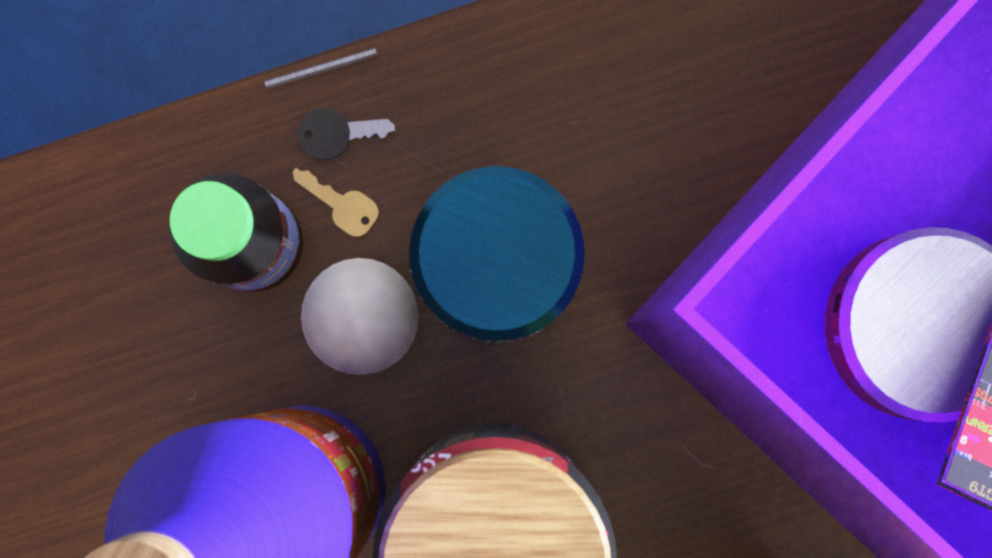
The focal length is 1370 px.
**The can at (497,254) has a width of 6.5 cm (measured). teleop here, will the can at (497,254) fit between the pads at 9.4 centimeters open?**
yes

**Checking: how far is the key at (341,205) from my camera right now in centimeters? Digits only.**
62.7

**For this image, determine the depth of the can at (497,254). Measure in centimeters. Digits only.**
50.7

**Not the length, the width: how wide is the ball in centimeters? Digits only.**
5

